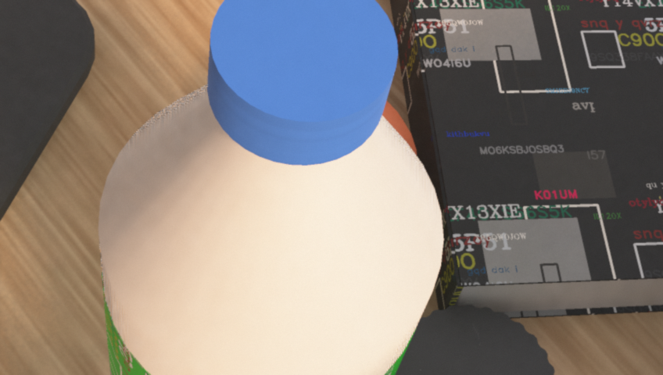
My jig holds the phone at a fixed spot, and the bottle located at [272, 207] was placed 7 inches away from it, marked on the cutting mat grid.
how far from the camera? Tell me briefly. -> Using the given value, 7 inches.
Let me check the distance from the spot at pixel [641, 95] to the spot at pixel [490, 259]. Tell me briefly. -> Straight line: 3 inches.
